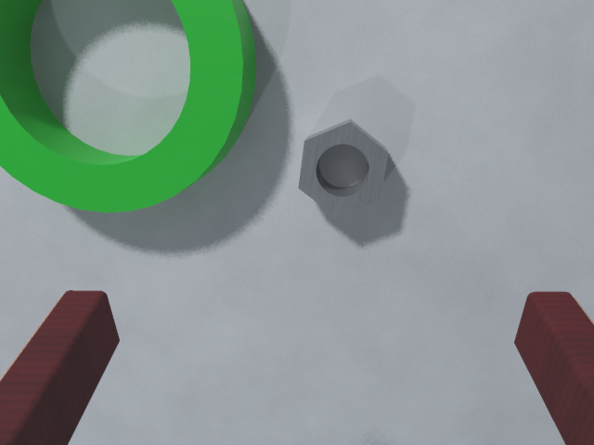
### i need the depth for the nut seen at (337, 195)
18.5 centimetres

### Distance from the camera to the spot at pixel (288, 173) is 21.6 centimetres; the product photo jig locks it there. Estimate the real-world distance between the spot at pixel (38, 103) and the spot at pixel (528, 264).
23.5 centimetres

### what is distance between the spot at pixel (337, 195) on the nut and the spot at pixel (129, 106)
10.3 centimetres

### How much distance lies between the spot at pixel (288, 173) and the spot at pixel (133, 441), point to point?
18 centimetres

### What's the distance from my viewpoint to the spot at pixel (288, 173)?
21.6 centimetres

